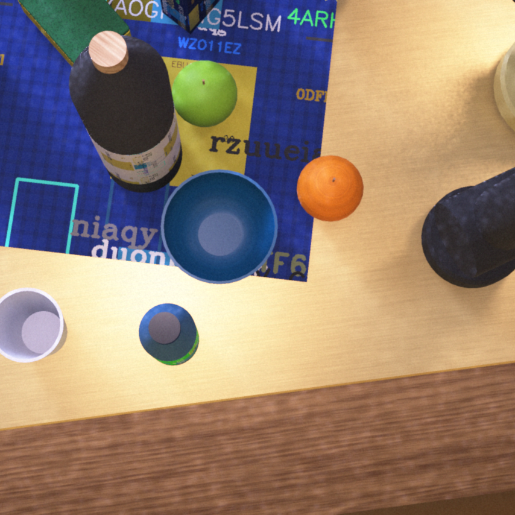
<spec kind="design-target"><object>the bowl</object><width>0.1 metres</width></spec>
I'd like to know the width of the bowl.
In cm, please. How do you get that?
Distance from the camera ≈ 101.2 cm
Edge pixels: (178, 186), (260, 267)
Size in the image = √((260 − 178)² + (267 − 186)²) = 115 px
Focal length ≈ 950 px
True size = distance from the camera × size in the image ÷ focal length = 101.2 × 115 ÷ 950 = 12.3 cm
